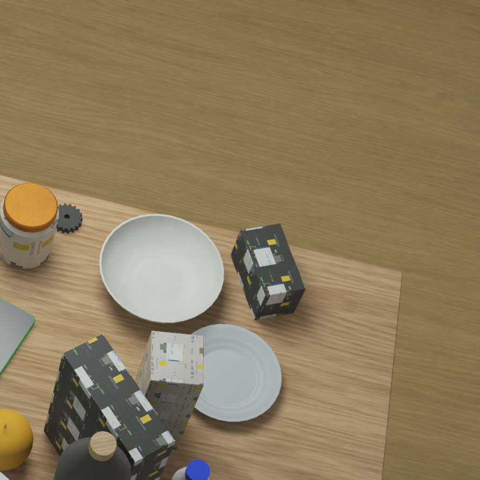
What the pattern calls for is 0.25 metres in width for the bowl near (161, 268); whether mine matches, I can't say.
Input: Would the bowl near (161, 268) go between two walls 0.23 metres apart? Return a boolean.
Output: true
